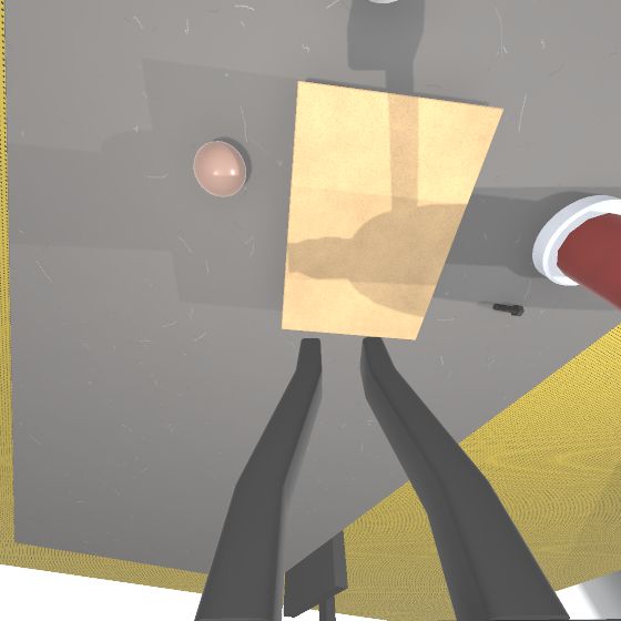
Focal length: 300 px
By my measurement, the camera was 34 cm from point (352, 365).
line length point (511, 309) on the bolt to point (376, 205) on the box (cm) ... 18.8
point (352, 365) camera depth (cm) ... 34
